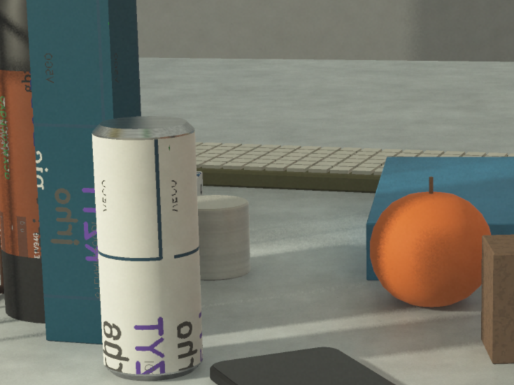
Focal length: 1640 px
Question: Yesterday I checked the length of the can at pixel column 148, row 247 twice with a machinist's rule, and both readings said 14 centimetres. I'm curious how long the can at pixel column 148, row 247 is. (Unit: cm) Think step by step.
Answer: Actual span = 14.0 cm (from the question)
So the length is 14.0 cm.
